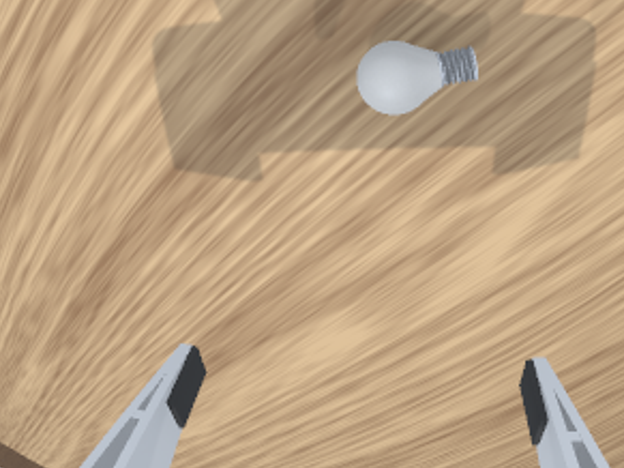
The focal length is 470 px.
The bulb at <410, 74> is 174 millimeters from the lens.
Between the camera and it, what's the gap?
174 millimeters.
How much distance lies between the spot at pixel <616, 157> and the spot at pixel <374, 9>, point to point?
Approx. 154 millimeters.
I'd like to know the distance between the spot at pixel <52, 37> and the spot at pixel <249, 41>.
Approx. 108 millimeters.
